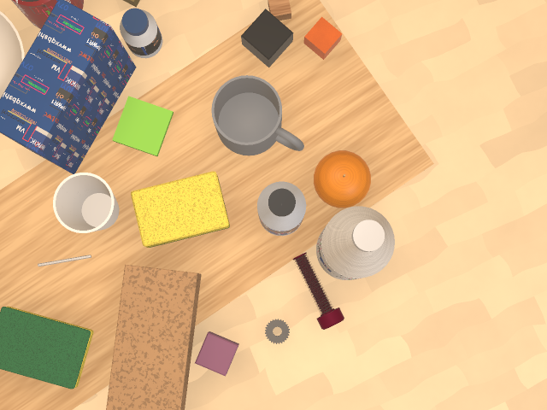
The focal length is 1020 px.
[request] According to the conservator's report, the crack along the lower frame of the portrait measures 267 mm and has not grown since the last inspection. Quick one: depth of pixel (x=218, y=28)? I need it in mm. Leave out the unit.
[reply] 1285
